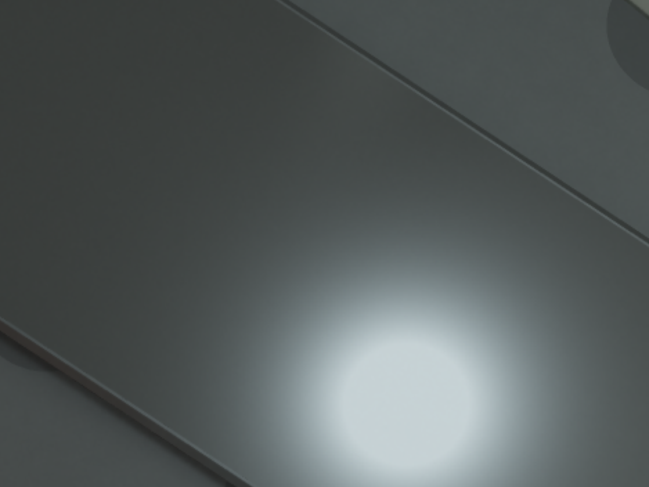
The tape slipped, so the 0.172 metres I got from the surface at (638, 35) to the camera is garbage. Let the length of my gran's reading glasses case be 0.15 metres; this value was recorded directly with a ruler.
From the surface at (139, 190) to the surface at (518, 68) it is 0.076 metres.
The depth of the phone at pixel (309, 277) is 0.21 metres.
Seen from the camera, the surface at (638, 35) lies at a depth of 0.236 metres.
